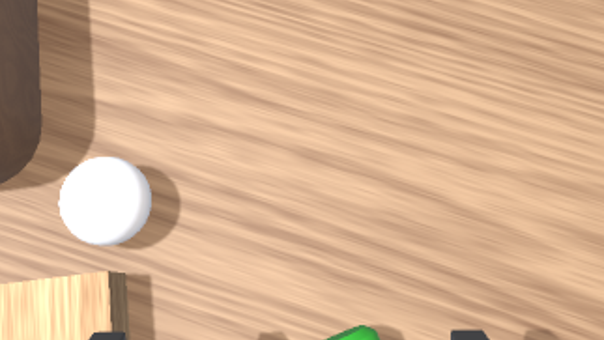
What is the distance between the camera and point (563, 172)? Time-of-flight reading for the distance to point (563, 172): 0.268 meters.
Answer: 0.268 meters
